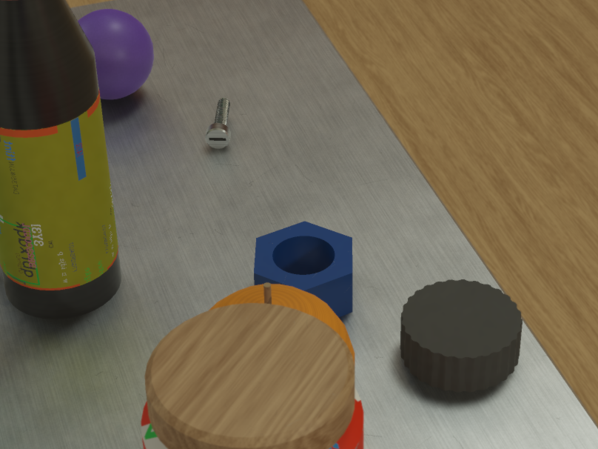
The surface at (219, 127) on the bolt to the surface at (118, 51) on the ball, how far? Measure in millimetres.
61
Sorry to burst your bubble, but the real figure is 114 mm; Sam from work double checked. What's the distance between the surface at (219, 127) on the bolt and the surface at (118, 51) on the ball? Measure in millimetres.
114
